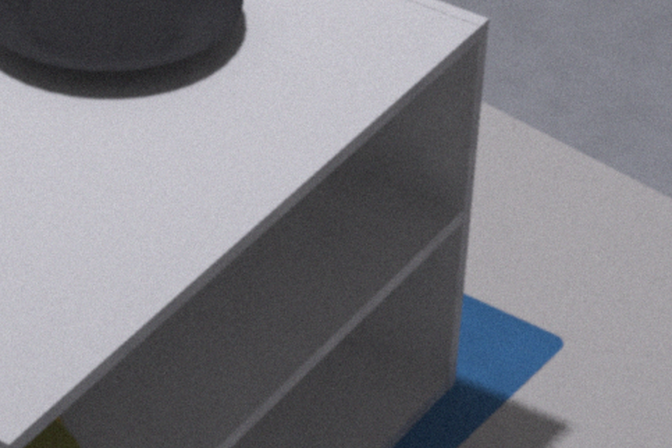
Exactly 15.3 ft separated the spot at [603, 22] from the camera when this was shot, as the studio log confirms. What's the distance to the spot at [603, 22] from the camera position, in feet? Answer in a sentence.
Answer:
Relative to the camera, the spot at [603, 22] sits at a depth of 15.3 ft.
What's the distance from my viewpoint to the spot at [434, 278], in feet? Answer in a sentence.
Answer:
The distance from the camera to the spot at [434, 278] is 8.5 ft.
